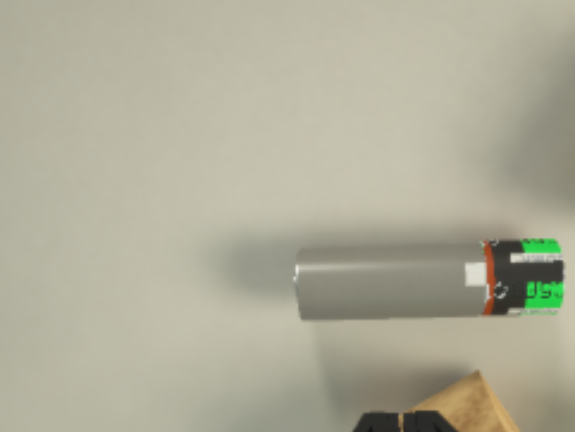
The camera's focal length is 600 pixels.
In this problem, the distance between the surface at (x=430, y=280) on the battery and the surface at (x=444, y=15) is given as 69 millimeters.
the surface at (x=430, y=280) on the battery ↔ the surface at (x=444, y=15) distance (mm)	69
